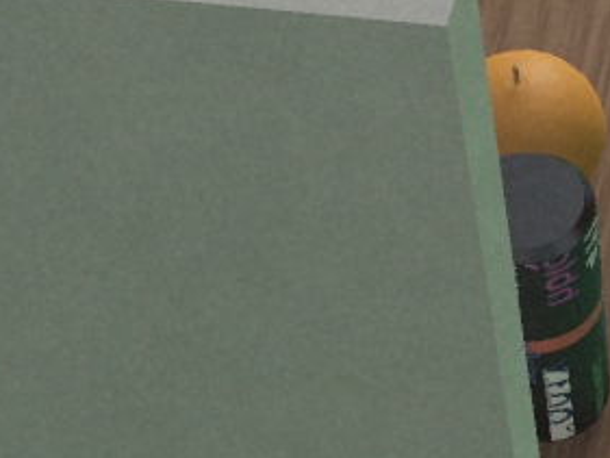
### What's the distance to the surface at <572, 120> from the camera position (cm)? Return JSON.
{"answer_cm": 83.1}

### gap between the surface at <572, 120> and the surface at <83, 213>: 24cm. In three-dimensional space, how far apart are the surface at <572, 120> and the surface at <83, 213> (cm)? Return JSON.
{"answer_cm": 24}

